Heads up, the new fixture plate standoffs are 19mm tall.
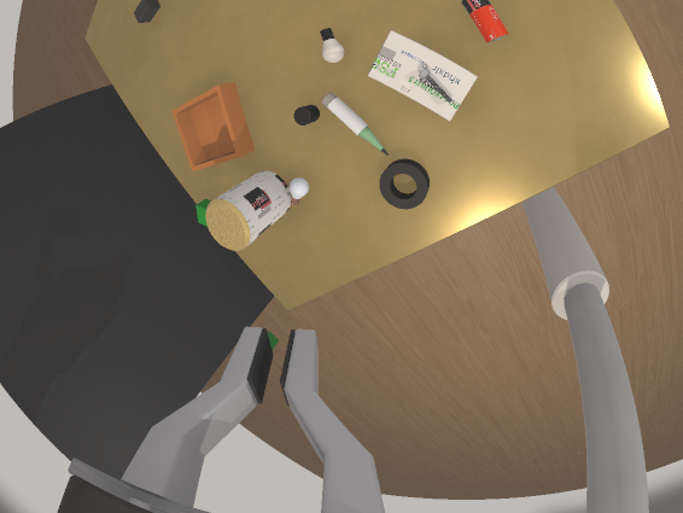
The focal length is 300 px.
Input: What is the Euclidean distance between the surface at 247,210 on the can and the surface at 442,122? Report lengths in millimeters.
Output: 246mm
